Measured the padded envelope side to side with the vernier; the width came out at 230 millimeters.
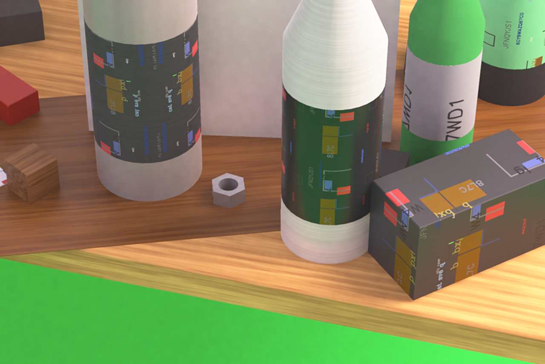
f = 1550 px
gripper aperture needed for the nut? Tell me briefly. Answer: Measured across, the nut comes to 26 millimeters.
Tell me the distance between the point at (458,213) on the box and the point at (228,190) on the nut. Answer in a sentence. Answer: Between the point at (458,213) on the box and the point at (228,190) on the nut, the distance is 219 millimeters.
